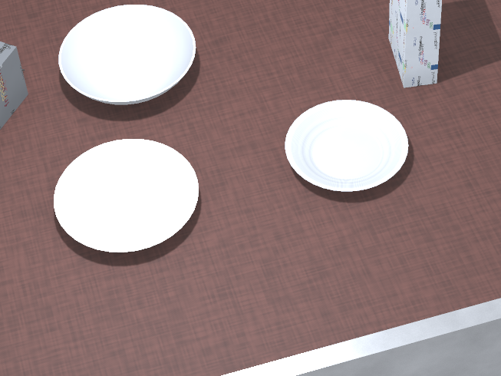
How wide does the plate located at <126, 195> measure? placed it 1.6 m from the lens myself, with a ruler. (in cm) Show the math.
Distance from the camera ≈ 160.0 cm (given)
Edges: (54, 195), (197, 195)
Apparent size = 197 - 54 = 143 px
Focal length ≈ 1370 px
Actual size = distance from the camera * apparent size / focal length = 160.0 * 143 / 1370 = 16.7 cm
